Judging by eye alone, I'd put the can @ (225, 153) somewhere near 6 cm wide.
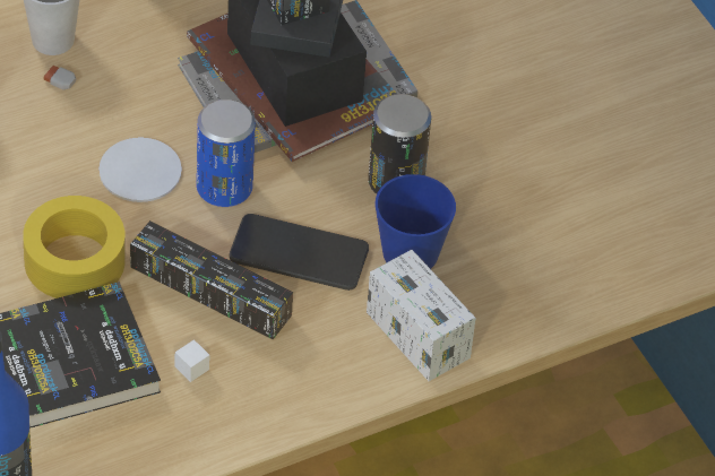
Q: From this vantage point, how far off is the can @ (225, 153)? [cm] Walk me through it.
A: True size ≈ 6.5 cm
Edges: (197, 153), (253, 153)
Apparent size = 253 - 197 = 56 px
Focal length ≈ 2970 px
Distance from the camera = focal length × true size / apparent size = 2970 × 6.5 / 56 = 344.7 cm
